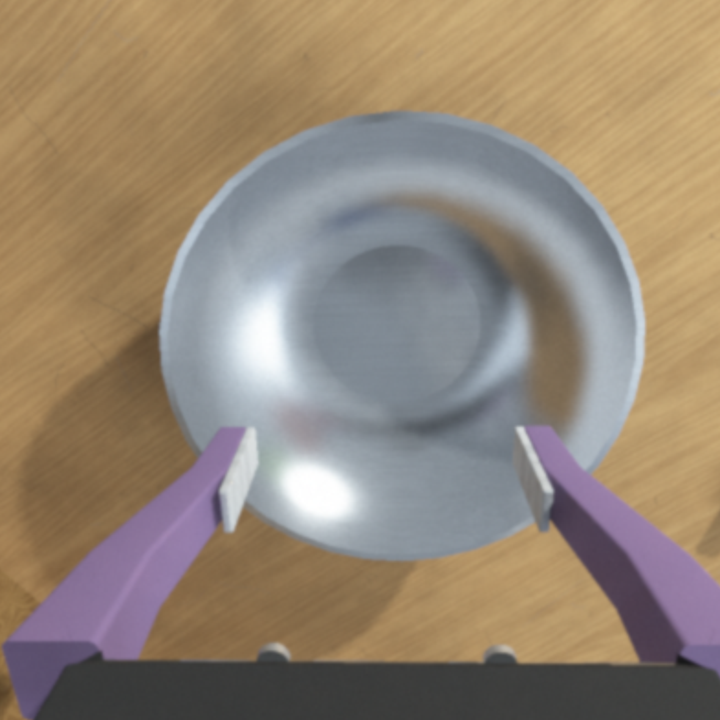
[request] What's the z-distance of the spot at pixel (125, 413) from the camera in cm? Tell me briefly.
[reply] I'd say 27.6 centimetres.
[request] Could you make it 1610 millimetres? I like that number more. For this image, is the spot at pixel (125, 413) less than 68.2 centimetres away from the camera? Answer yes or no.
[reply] yes
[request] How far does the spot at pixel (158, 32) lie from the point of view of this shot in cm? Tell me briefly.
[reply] Somewhere near 21 centimetres.
